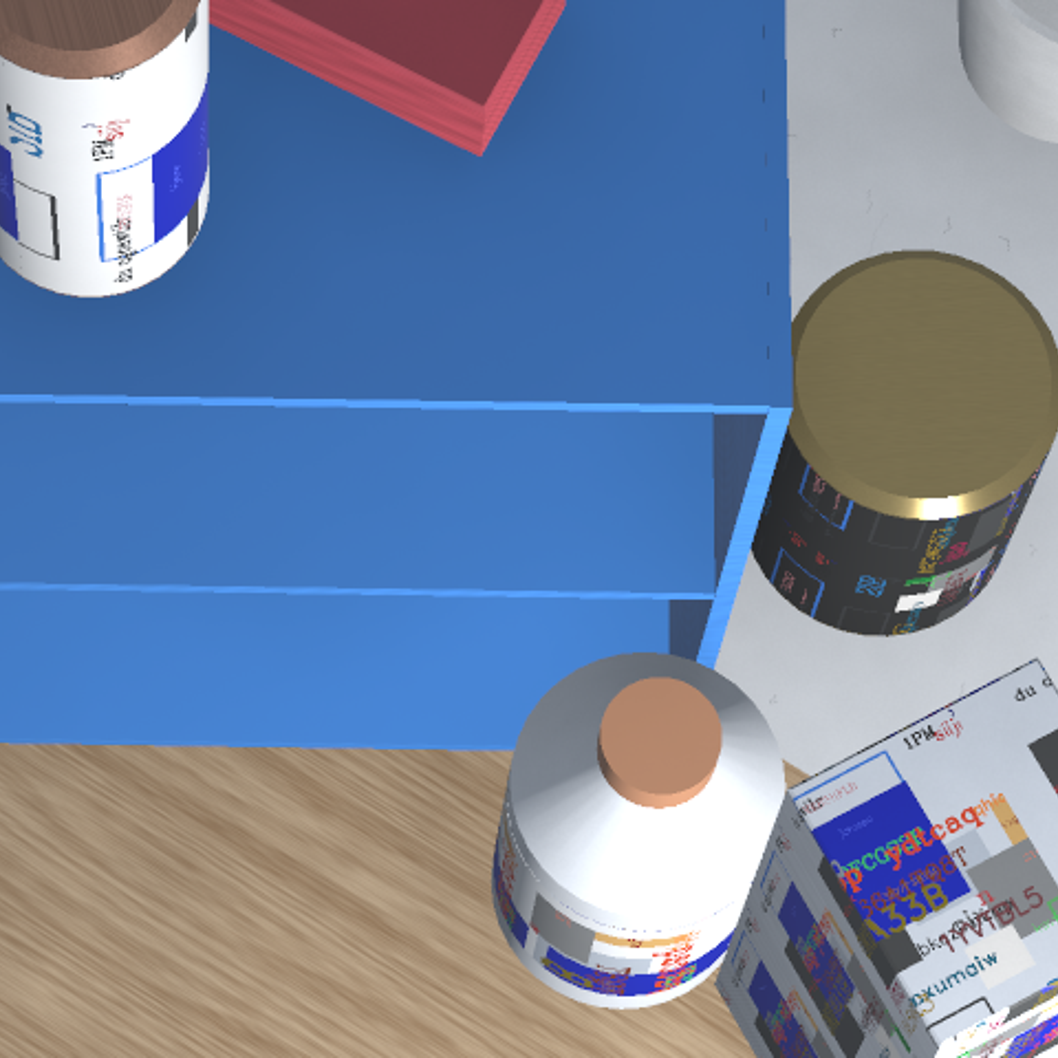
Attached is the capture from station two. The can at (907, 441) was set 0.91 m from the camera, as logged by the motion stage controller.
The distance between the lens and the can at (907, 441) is 0.91 m.
